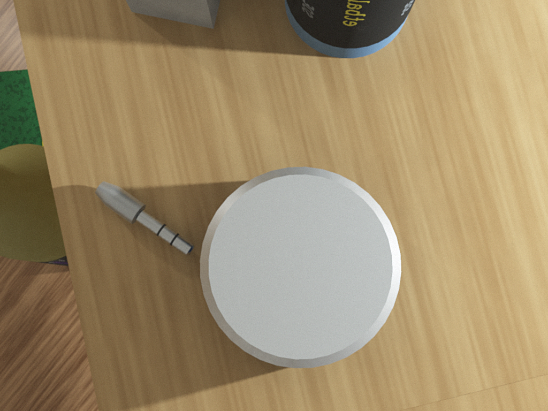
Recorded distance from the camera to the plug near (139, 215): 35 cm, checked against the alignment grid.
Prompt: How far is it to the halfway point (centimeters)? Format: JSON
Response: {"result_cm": 17.5}

